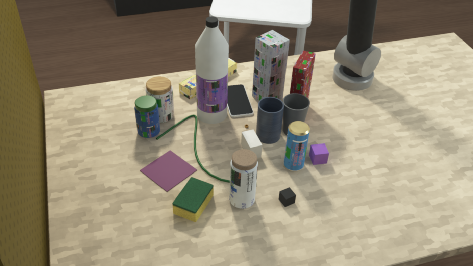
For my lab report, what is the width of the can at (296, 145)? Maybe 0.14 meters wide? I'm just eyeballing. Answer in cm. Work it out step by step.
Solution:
Depth ~ 130.2 cm
Edge pixels: (286, 144), (306, 147)
Span in pixels = sqrt((306 - 286)**2 + (147 - 144)**2) = 20 px
Focal length ~ 520 px
True span = depth * span in pixels / focal length = 130.2 * 20 / 520 = 5.0 cm
